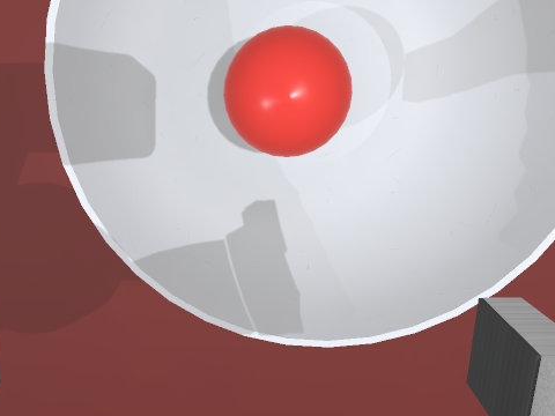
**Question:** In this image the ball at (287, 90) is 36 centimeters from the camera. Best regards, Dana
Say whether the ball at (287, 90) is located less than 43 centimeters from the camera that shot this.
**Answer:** Yep

